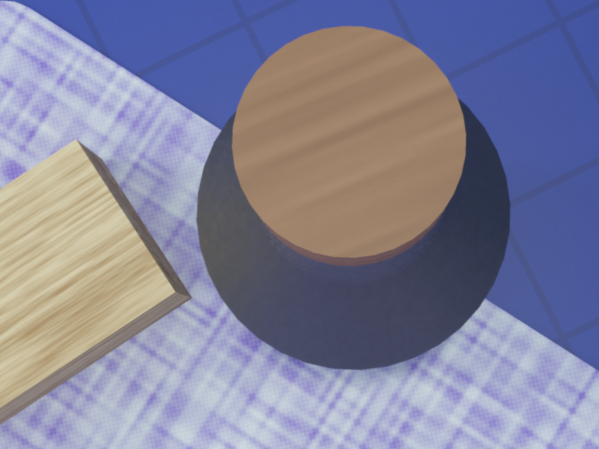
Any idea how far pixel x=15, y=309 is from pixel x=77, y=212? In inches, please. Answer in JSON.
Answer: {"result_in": 1.2}
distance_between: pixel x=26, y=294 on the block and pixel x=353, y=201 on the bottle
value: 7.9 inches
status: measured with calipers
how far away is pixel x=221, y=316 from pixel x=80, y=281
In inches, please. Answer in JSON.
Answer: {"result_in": 1.9}
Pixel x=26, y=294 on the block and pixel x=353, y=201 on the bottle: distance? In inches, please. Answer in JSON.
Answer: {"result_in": 7.9}
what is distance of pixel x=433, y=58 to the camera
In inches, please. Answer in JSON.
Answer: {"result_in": 15.9}
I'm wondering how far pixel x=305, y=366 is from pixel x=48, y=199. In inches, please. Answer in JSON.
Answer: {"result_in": 3.3}
